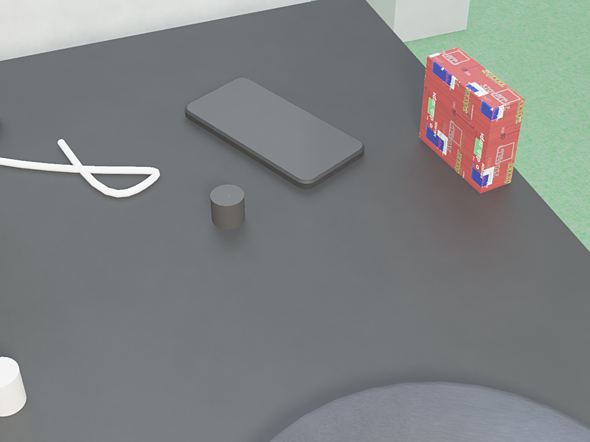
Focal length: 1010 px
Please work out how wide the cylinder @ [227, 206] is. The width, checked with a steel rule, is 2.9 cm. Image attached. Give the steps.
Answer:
Physical size = 2.9 cm (as stated)
Answer: 2.9 cm
